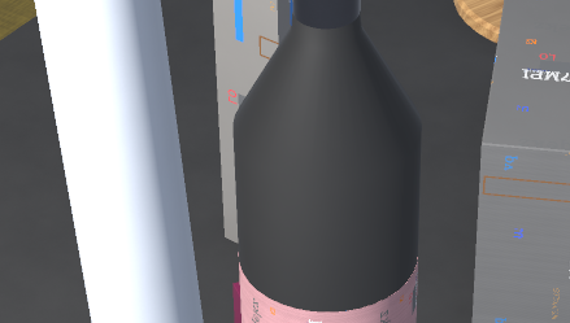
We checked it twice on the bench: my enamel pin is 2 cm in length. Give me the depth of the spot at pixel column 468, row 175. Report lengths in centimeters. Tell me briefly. Looks like 120.9 cm.
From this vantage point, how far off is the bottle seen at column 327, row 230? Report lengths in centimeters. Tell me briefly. About 84.3 cm.
